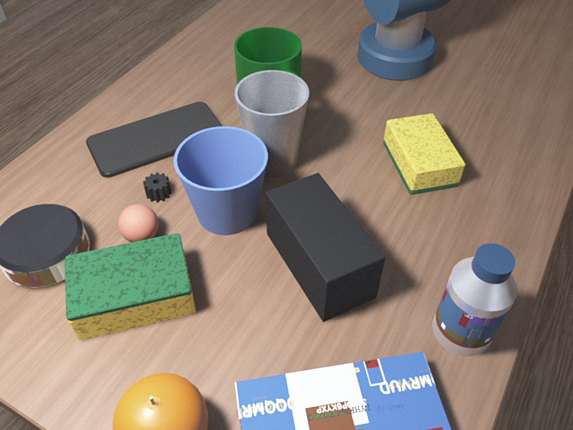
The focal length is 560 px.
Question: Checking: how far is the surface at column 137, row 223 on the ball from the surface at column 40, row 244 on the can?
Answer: Around 92 mm, point to point.

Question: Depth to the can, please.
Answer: The can sits about 536 mm away.

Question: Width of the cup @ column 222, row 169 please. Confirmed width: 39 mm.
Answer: You said it's 39 mm.

